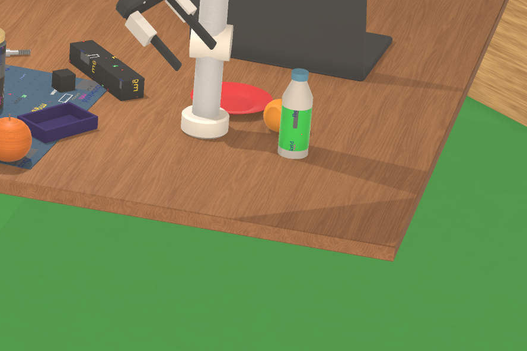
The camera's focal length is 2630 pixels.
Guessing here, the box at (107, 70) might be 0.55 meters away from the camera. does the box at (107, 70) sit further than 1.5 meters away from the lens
yes
